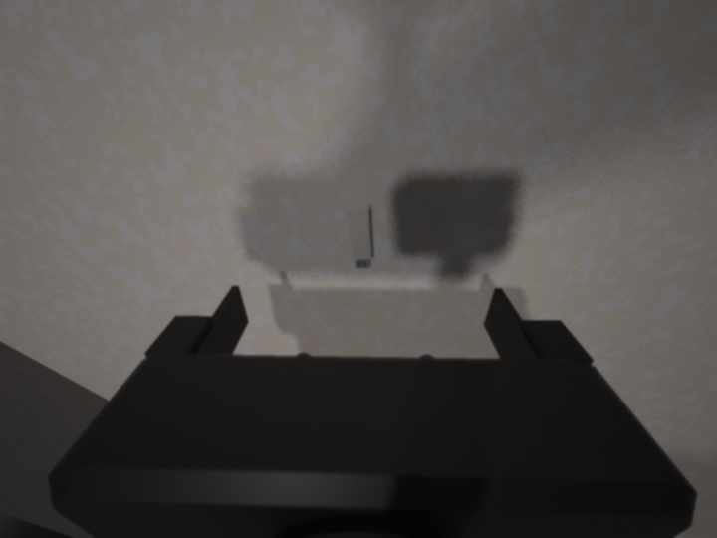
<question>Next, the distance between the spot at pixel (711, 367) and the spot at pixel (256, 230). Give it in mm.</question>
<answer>About 312mm.</answer>
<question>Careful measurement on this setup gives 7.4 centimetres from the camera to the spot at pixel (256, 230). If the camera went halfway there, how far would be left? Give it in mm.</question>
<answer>That would be 37mm.</answer>
